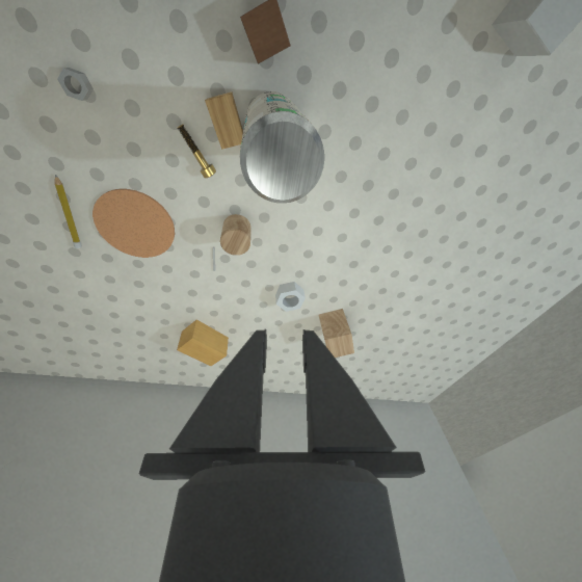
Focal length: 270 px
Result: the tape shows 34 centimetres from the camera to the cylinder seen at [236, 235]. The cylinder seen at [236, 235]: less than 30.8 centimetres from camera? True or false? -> false
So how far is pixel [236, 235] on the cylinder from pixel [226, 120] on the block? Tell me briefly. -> 12.4 centimetres
